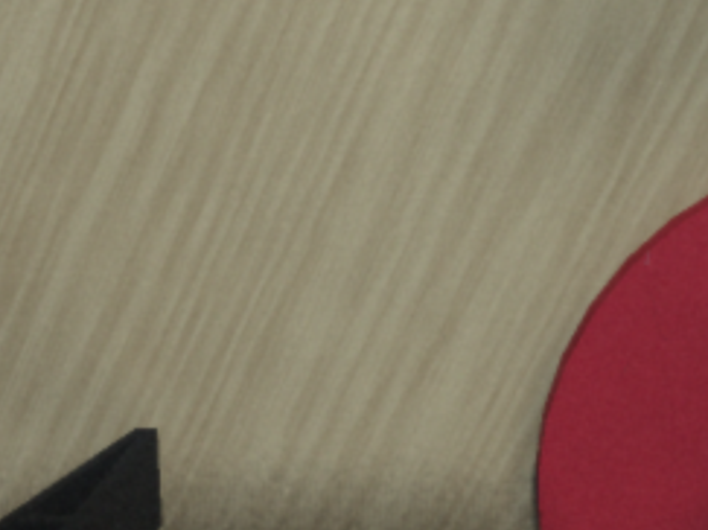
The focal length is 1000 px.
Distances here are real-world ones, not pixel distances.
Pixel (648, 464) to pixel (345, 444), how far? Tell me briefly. Pixel (648, 464) and pixel (345, 444) are 4.5 cm apart.
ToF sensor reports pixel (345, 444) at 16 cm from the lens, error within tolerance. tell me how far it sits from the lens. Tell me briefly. Measured from the camera, pixel (345, 444) is 16 cm away.
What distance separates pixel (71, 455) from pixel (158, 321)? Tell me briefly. The distance from pixel (71, 455) to pixel (158, 321) is 2.6 cm.
